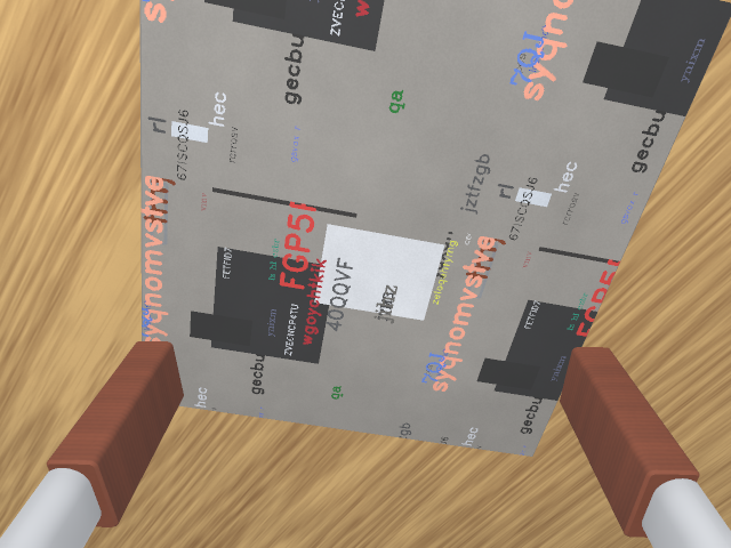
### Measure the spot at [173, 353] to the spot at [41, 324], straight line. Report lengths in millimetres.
193 mm

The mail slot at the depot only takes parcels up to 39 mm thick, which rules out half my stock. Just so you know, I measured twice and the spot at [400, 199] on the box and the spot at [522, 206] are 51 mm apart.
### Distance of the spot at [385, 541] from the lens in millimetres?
344 mm

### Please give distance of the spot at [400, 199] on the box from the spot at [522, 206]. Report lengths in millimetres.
51 mm

